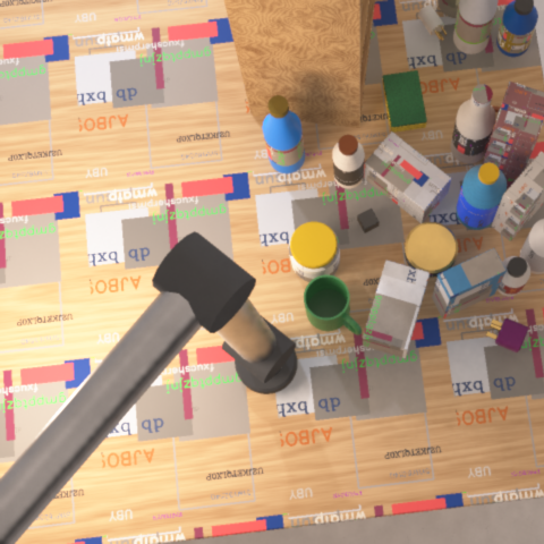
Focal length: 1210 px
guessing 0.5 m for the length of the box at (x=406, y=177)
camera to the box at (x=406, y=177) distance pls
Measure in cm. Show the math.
True size ≈ 13.2 cm
Edge pixels: (374, 152), (439, 203)
Size in pixels = √((439 − 374)² + (203 − 152)²) = 83 px
Depth = focal length × true size ÷ size in pixels = 1210 × 13.2 ÷ 83 = 192.4 cm
